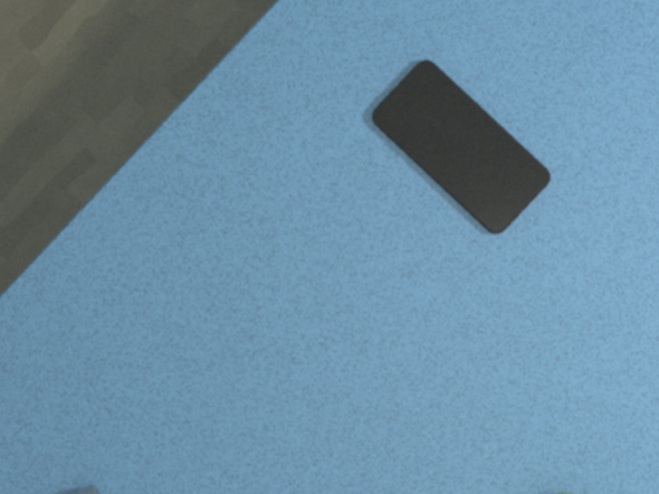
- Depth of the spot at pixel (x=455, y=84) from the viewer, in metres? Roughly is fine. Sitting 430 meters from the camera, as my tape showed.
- It looks closer to 1.5 meters, so I'd double-check that 430 meters.
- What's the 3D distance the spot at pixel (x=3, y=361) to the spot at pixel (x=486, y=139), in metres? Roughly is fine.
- ~0.4 meters
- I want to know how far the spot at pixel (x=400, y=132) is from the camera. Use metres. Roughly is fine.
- ~1.5 meters
